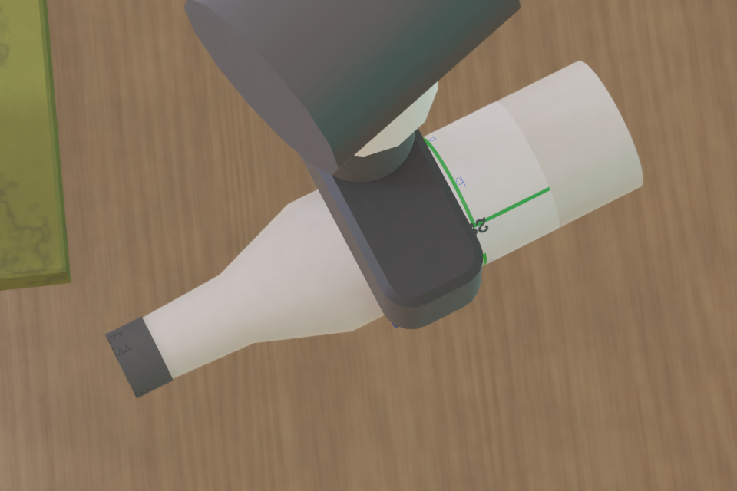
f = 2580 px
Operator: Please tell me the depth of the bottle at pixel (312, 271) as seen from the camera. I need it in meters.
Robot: 1.06
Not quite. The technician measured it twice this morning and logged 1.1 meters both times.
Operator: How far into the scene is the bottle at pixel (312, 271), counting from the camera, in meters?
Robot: 1.1
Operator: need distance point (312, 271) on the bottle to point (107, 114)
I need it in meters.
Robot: 1.27
